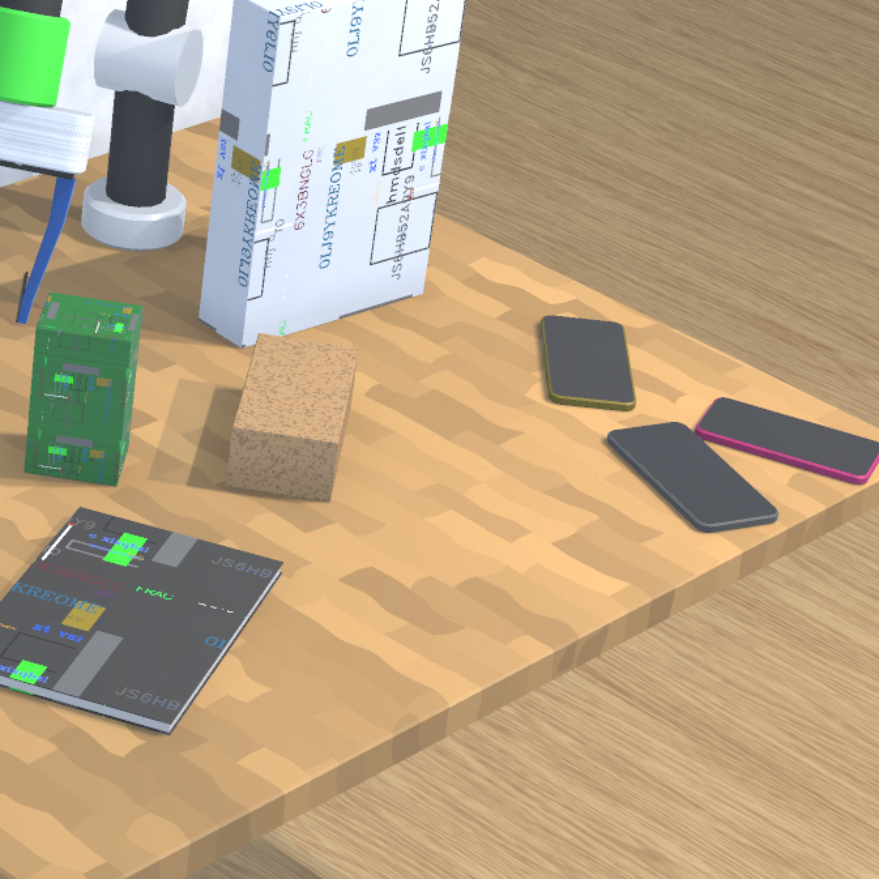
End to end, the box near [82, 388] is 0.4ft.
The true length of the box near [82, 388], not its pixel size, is 0.4ft.
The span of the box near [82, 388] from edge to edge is 0.2ft.
